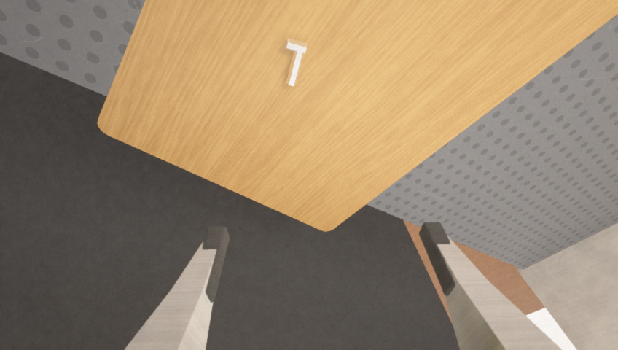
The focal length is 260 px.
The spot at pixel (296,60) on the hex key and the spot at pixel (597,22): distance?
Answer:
303 millimetres
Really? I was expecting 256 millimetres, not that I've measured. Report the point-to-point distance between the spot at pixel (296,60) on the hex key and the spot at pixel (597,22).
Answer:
303 millimetres
